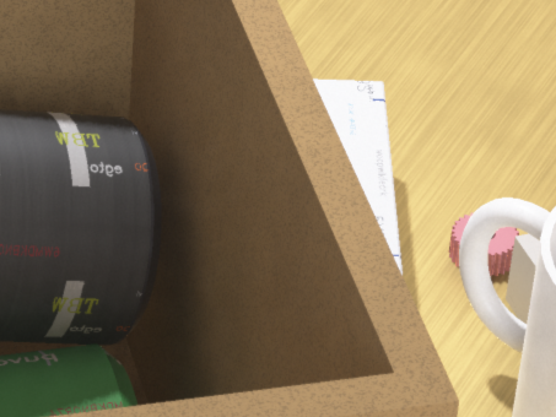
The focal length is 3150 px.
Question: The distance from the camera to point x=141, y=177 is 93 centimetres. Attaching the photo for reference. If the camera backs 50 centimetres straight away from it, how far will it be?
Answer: 143 centimetres

